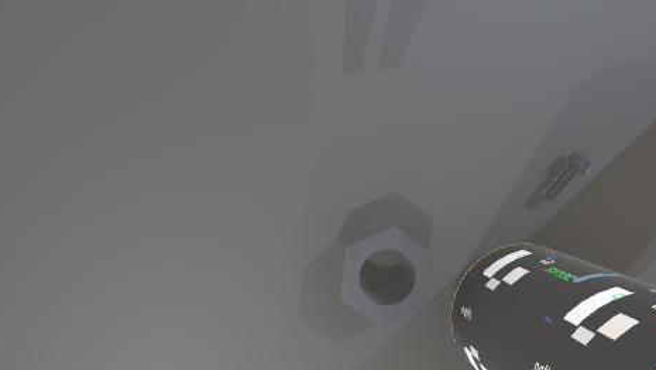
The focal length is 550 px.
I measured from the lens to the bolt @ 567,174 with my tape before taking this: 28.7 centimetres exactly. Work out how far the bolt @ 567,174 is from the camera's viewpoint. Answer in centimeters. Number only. 28.7
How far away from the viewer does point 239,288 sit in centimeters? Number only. 27.3
